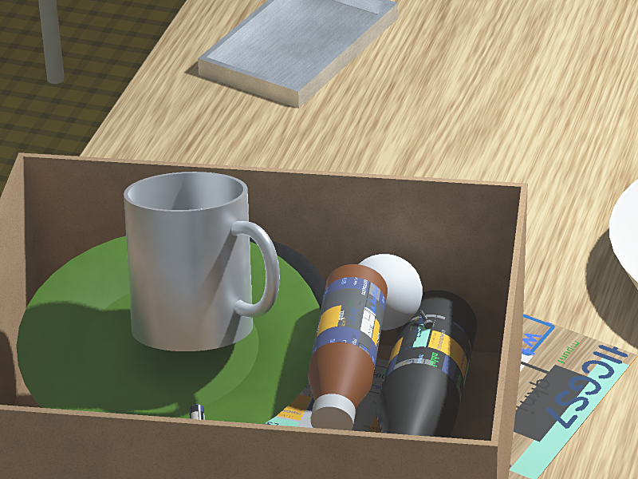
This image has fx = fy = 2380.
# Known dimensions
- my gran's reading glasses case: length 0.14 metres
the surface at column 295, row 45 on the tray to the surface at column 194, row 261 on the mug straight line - 0.64 metres
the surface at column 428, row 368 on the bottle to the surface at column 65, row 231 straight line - 0.34 metres
